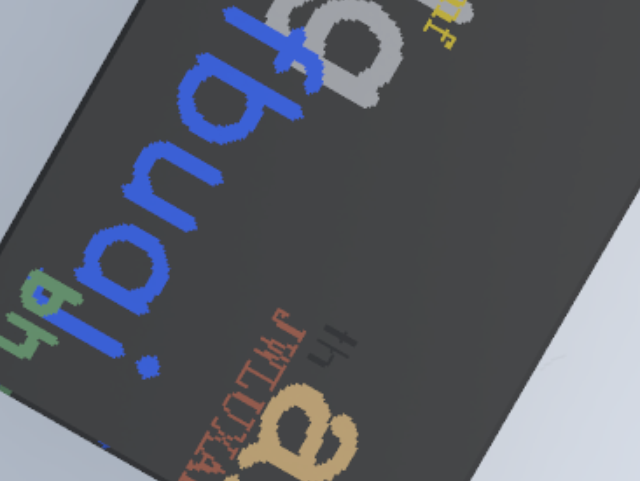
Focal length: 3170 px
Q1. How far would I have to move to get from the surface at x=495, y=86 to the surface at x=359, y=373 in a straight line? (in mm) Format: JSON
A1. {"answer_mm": 37}

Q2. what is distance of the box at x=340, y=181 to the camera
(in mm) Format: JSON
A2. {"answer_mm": 371}

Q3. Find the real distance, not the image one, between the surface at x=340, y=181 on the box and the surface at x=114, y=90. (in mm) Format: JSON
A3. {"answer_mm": 28}

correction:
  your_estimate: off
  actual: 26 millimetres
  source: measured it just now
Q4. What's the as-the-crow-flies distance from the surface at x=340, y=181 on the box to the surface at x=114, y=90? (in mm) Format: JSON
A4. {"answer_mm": 26}

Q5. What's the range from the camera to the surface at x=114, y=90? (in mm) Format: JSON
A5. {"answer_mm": 338}

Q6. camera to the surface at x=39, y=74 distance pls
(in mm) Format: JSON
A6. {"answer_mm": 364}

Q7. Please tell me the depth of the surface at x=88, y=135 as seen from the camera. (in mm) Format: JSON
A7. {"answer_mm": 338}

